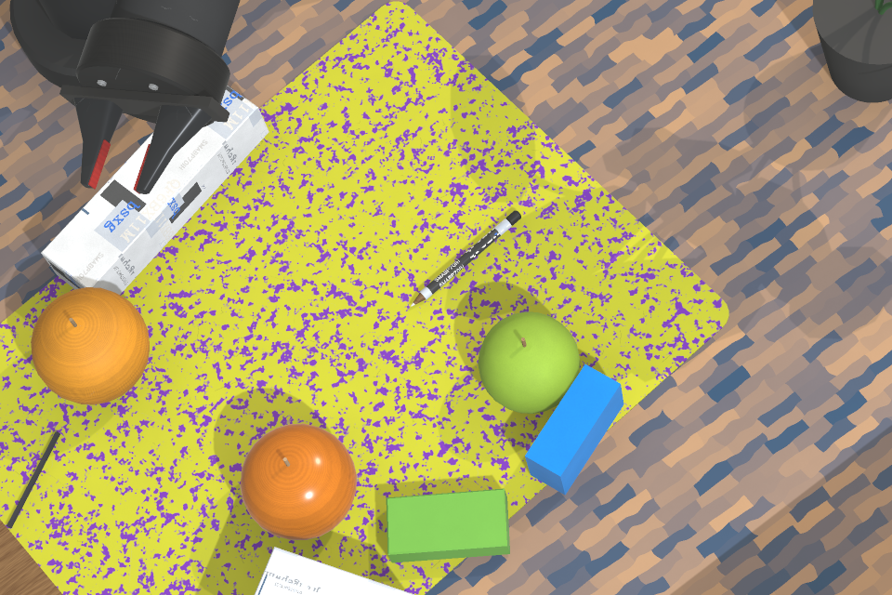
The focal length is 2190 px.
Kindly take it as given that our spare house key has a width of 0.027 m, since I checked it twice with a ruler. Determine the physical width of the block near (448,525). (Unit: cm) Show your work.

Distance from the camera ≈ 140.7 cm
Endpoints: (444, 493), (449, 557)
Size in the image = √((449 - 444)² + (557 - 493)²) = 64 px
Actual size = distance from the camera · size in the image / focal length = 140.7 · 64 / 2190 = 4.1 cm
